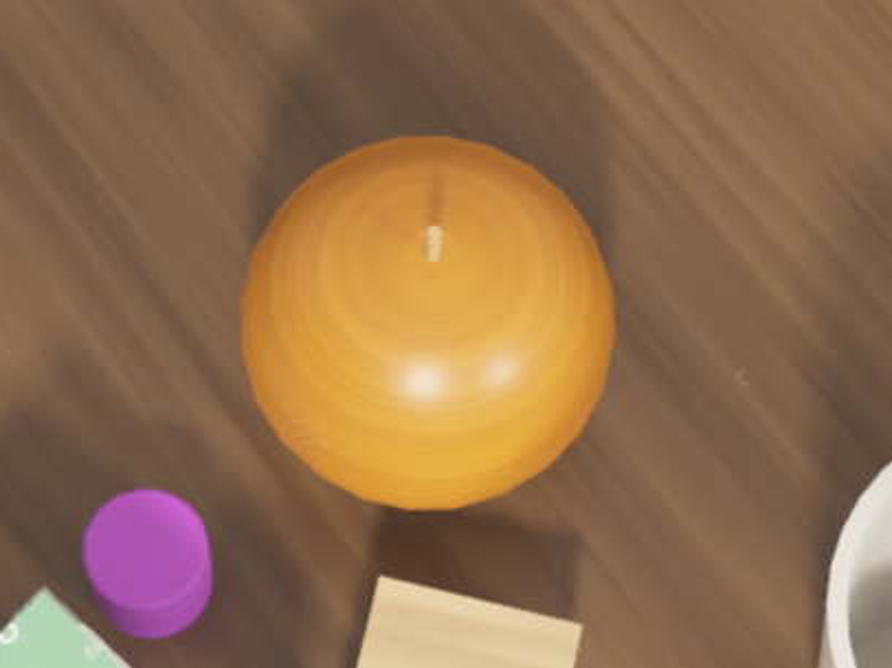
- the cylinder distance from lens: 0.481 m
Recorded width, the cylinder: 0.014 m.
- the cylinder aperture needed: 0.014 m
